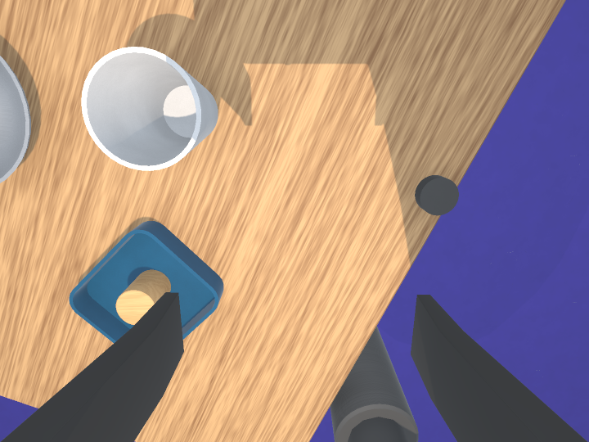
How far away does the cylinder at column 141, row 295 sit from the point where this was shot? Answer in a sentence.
The cylinder at column 141, row 295 is at a depth of 320 mm.
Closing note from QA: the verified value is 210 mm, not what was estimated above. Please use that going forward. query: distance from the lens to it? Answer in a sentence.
The cylinder at column 141, row 295 is at a depth of 210 mm.
